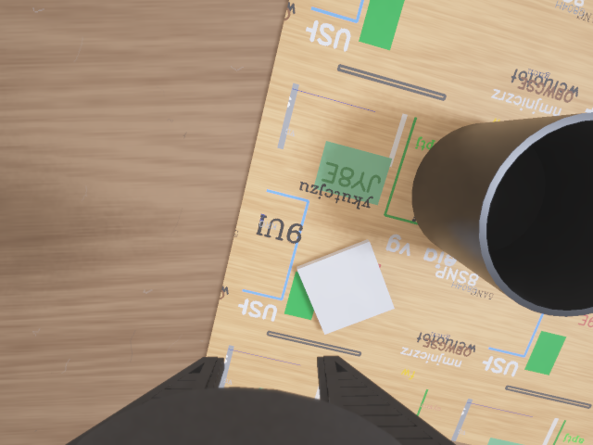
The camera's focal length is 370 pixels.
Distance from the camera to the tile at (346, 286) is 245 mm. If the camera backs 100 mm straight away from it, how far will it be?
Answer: 345 mm
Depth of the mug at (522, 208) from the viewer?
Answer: 238 mm
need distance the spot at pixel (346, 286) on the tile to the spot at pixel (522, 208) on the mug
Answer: 124 mm
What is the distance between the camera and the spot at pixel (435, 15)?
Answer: 216 mm
